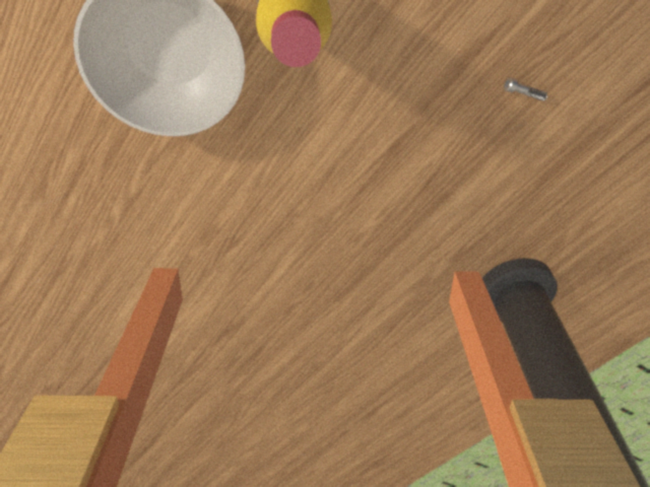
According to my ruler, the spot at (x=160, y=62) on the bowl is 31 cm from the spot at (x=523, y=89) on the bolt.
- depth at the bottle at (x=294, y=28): 32 cm
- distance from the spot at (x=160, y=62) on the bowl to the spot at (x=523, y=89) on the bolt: 31 cm
